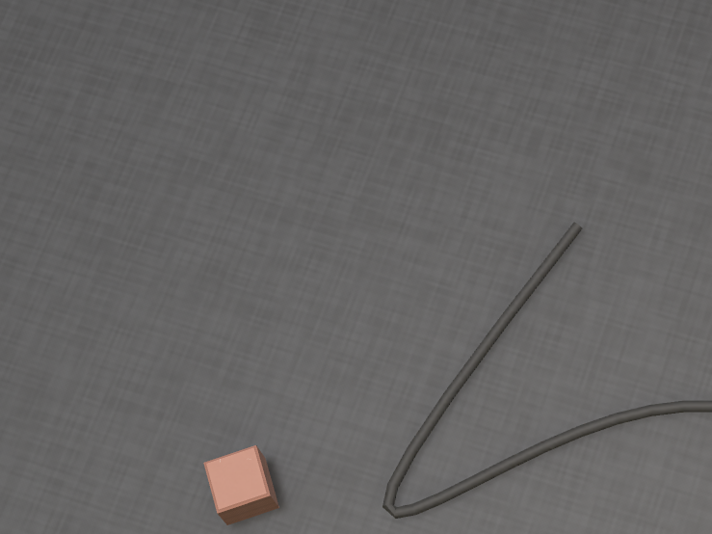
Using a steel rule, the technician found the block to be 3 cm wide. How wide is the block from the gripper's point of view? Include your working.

Real size ≈ 3.0 cm (from the question)
There's nothing to calculate: the width is 3.0 cm.
